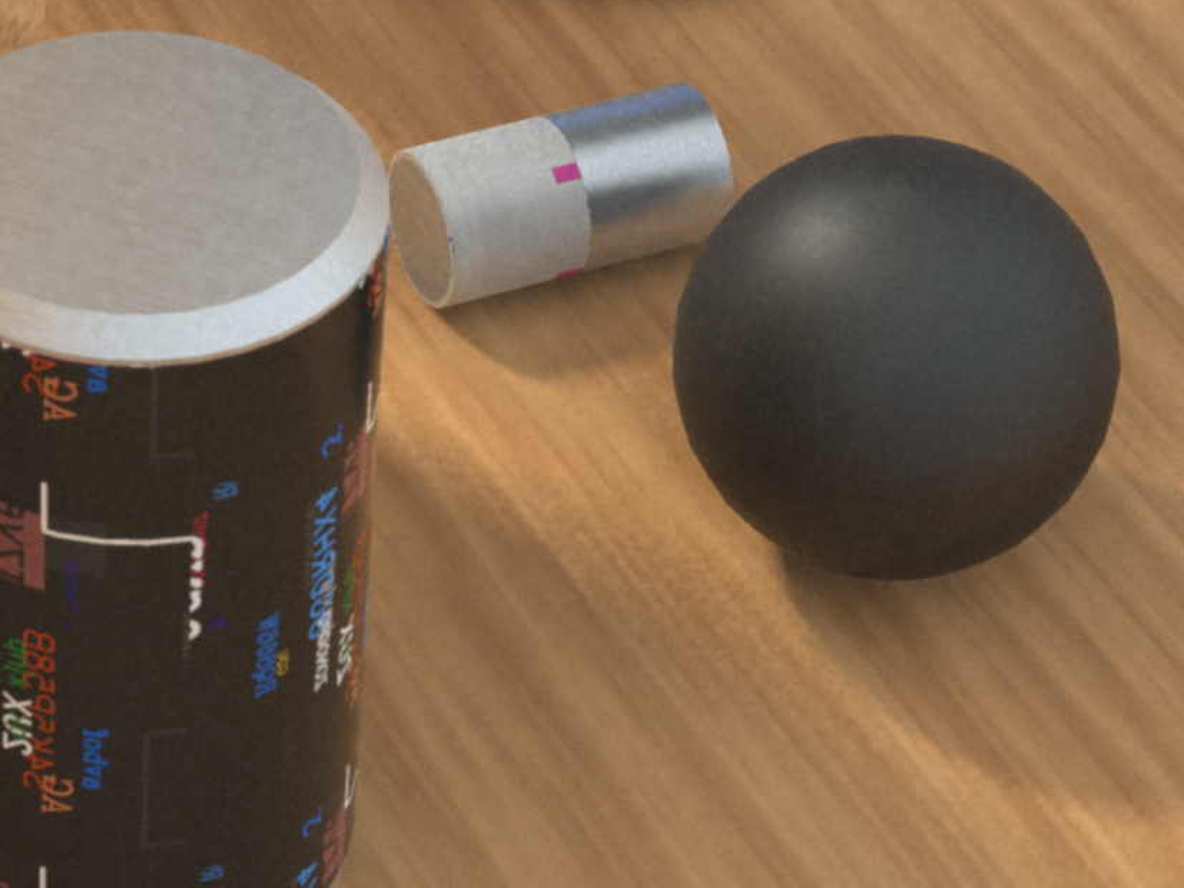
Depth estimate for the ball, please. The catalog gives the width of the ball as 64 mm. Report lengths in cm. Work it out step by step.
Actual size = 6.4 cm (your figure)
Edges: (698, 456), (1094, 258)
Size in the image = √((1094 − 698)² + (456 − 258)²) = 443 px
Focal length ≈ 5270 px
Distance from the camera = focal length × actual size / size in the image = 5270 × 6.4 / 443 = 76.1 cm
